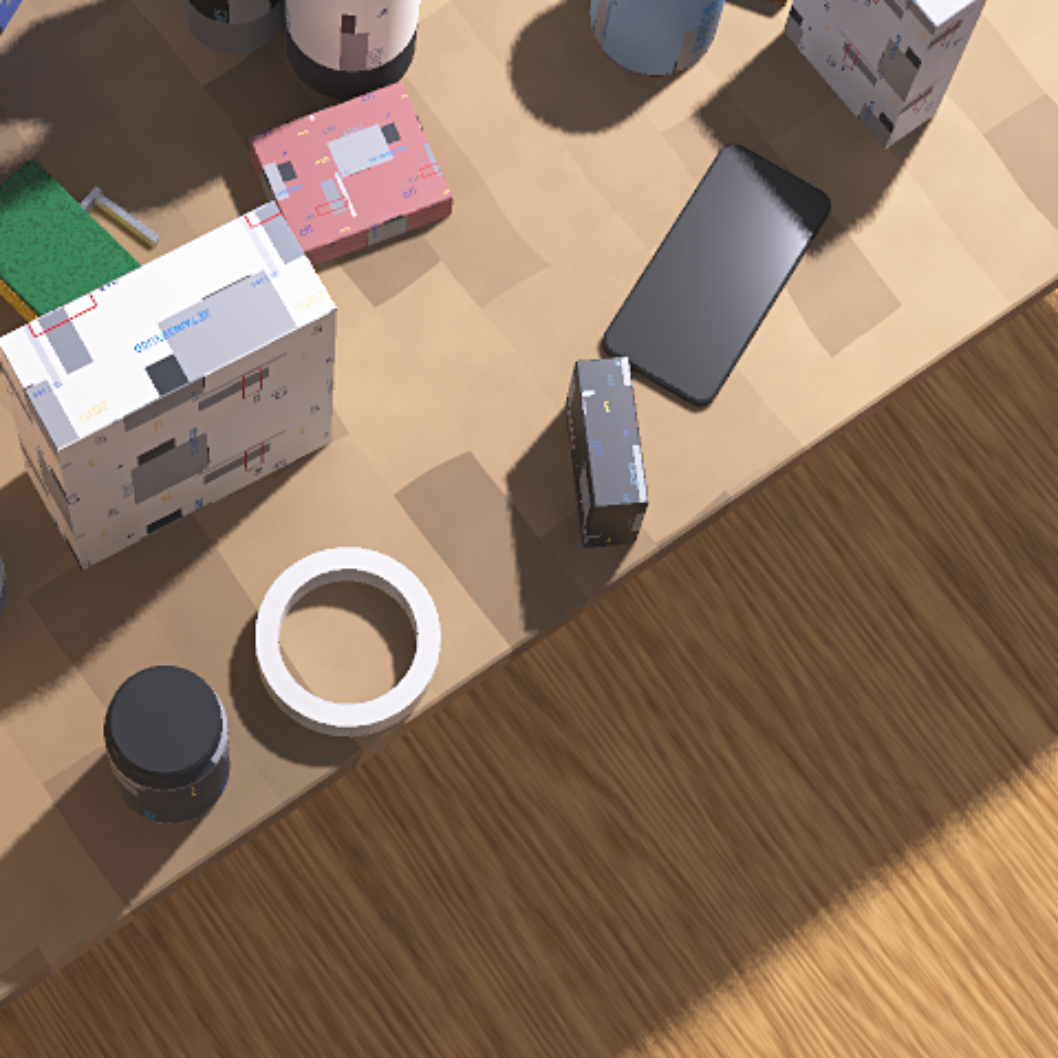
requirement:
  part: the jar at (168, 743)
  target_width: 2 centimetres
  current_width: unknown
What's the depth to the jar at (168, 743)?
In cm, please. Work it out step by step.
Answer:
True span ≈ 6.4 cm
Endpoints: (106, 745), (228, 745)
Apparent span = 228 − 106 = 122 px
Focal length ≈ 3430 px
Depth = focal length × true span ÷ apparent span = 3430 × 6.4 ÷ 122 = 179.9 cm
